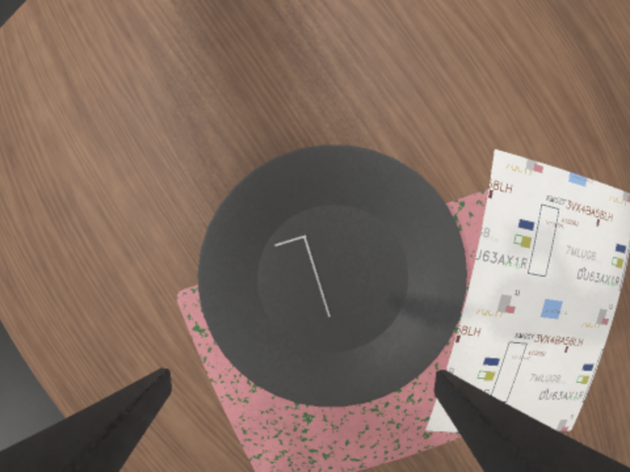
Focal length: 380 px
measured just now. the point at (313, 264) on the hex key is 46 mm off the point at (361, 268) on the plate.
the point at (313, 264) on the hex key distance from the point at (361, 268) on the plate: 46 mm.
